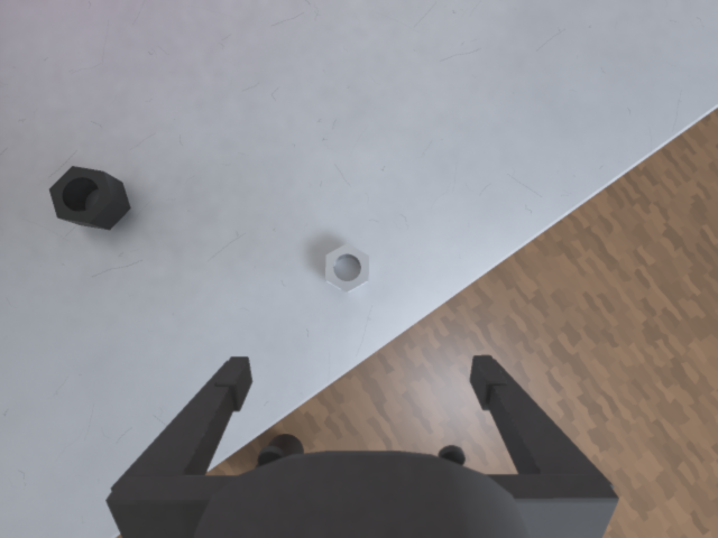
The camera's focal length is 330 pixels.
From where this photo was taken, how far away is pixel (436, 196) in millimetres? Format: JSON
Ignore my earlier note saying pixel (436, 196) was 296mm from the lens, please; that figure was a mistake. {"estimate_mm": 218}
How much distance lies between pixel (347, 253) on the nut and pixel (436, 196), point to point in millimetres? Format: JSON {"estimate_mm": 73}
